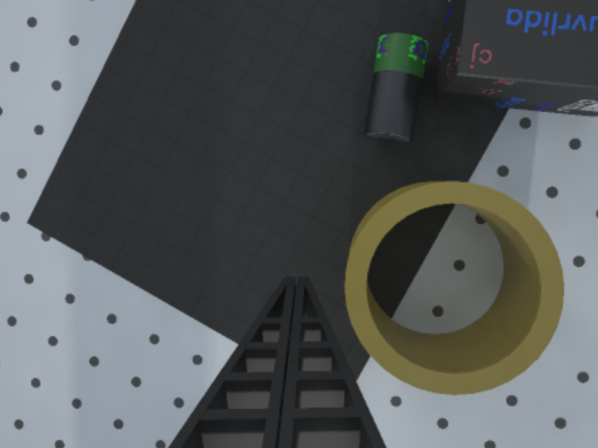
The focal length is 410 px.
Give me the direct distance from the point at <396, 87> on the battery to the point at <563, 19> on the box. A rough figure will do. 7 centimeters
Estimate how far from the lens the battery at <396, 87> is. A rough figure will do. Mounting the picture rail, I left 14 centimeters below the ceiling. 20 centimeters
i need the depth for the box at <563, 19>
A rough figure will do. 15 centimeters
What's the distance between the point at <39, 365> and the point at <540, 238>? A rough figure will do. 29 centimeters
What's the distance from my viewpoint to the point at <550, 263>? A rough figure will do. 17 centimeters
